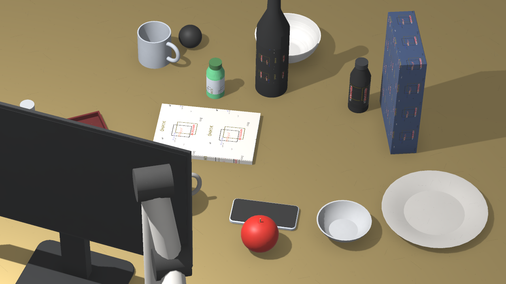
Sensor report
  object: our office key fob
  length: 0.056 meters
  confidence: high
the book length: 0.23 meters
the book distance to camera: 3.89 meters
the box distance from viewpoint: 3.71 meters
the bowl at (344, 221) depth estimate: 3.71 meters
